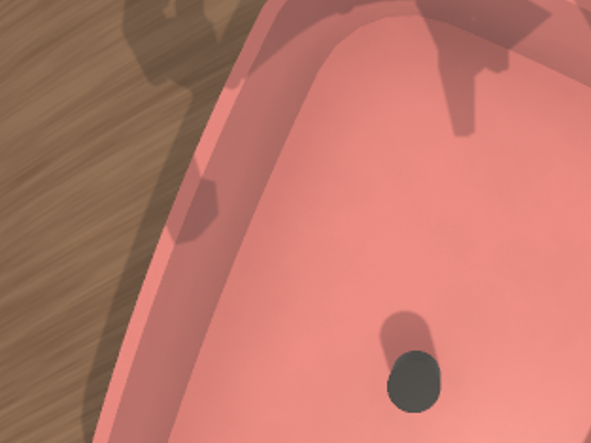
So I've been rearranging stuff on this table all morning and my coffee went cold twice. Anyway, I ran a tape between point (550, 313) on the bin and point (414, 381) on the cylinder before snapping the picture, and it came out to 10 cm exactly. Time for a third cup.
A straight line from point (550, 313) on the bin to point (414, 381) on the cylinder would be 10 cm long.
